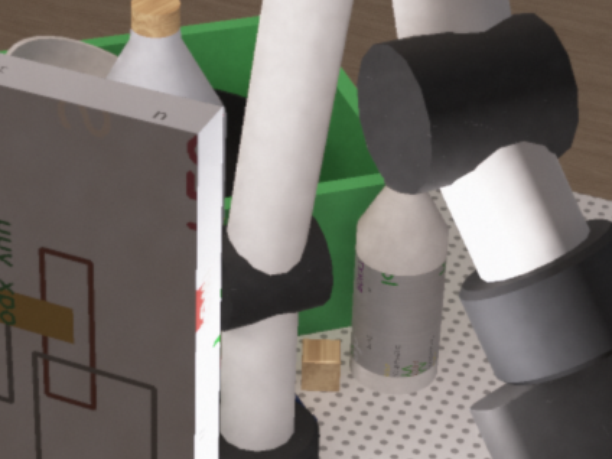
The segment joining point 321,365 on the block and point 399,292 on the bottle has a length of 8 cm.
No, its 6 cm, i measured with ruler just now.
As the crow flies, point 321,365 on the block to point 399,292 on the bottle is 6 cm.
